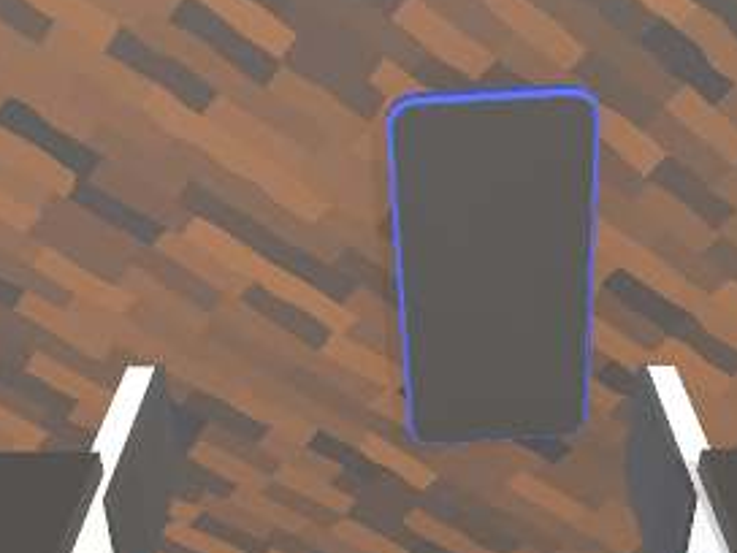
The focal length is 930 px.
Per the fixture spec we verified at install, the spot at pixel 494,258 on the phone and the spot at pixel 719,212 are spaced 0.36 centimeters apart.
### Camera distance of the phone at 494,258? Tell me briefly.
The camera is 35.3 centimeters from the phone at 494,258.

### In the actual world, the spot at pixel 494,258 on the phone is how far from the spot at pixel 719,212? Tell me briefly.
About 8.8 centimeters, going by the photo. Is 0.36 centimeters a typo?

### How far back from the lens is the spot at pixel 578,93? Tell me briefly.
It's roughly 31.8 centimeters from the lens.

